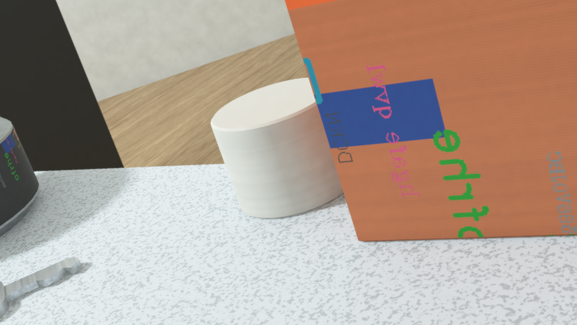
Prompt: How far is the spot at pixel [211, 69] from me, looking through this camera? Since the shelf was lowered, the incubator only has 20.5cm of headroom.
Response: Roughly 353.8cm

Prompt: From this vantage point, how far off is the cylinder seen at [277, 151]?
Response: Roughly 23cm

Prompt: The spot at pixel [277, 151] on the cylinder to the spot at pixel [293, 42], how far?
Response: Roughly 335.1cm

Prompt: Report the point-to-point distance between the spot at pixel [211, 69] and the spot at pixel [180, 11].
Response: Roughly 29.6cm

